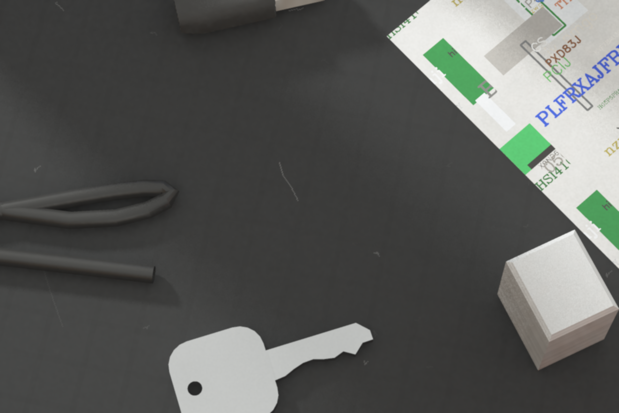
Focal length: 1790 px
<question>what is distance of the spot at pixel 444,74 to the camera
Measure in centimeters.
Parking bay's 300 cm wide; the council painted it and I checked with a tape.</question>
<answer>51.4</answer>
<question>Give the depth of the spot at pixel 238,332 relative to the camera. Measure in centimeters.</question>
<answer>48.6</answer>
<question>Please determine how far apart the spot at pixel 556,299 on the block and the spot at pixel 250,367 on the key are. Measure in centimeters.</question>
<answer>8.5</answer>
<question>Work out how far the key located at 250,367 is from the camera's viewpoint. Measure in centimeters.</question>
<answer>48.2</answer>
